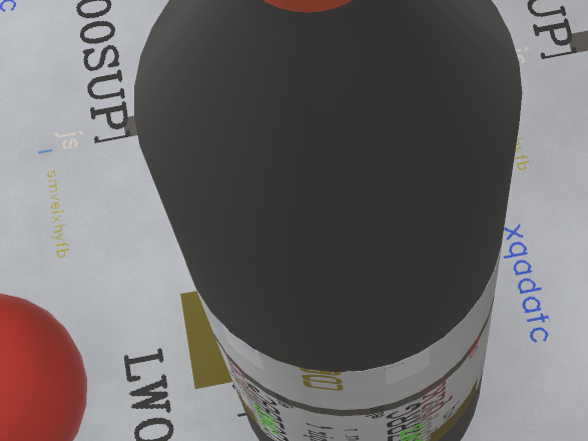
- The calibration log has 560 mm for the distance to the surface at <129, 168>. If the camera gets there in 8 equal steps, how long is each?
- Going by the figure you gave, it's 70 mm.
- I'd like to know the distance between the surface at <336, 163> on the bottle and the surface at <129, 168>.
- 275 mm
